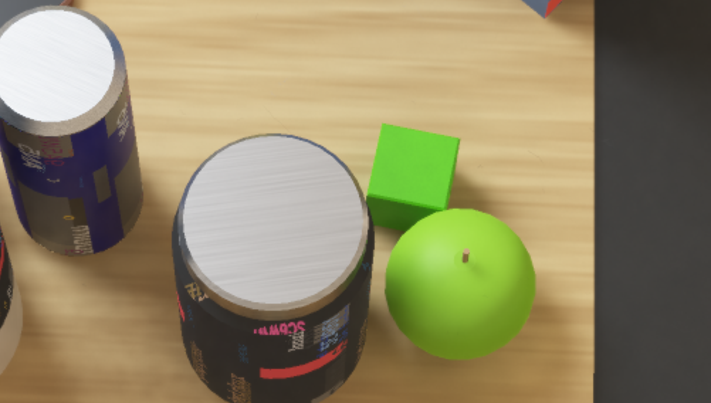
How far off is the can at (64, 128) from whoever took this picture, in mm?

Roughly 920 millimeters.

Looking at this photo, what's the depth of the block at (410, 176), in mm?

The depth is 1024 millimeters.

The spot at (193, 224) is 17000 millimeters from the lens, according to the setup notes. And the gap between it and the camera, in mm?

That 17000 millimeters doesn't fit this picture. I'd estimate 915 millimeters.

